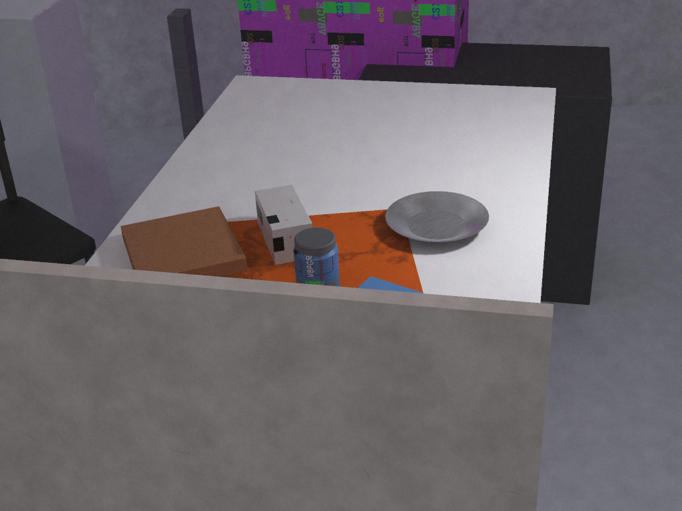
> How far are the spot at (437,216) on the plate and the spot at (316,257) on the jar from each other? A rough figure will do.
32 cm.
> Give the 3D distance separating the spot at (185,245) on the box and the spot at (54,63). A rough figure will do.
167 cm.
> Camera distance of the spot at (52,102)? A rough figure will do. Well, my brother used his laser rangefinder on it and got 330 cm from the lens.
330 cm.
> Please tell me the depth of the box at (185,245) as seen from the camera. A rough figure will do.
173 cm.
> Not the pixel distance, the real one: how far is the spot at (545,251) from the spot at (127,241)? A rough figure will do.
181 cm.
